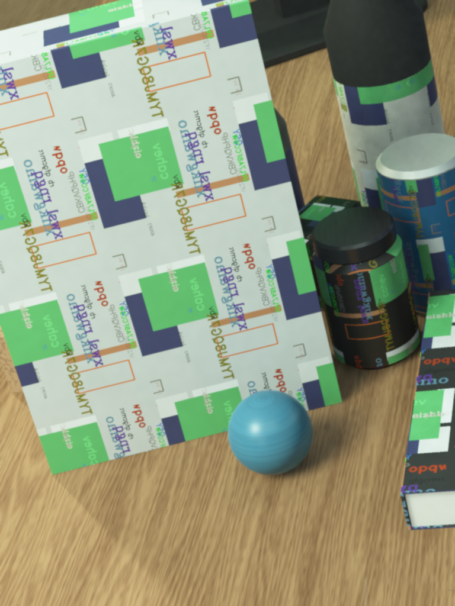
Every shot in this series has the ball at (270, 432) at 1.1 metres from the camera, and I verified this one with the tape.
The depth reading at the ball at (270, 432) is 1.1 metres.
